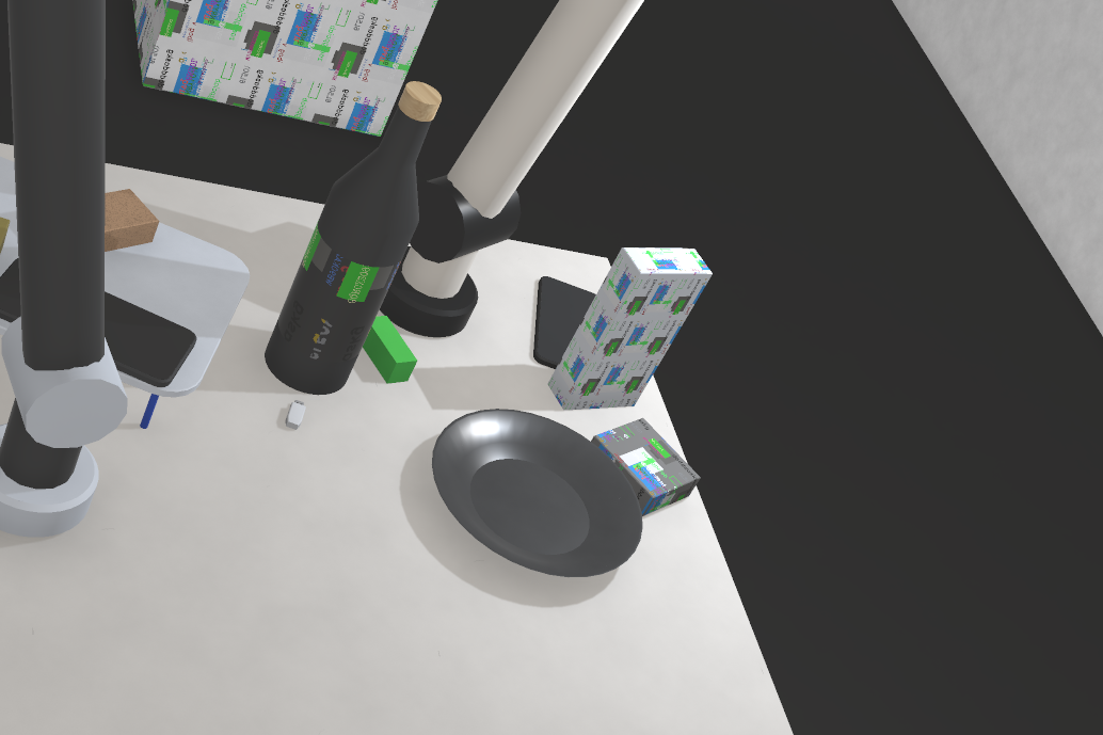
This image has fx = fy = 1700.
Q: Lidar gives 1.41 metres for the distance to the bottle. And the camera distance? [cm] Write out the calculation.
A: Distance = 141.0 cm (as stated)
Answer: 141.0 cm
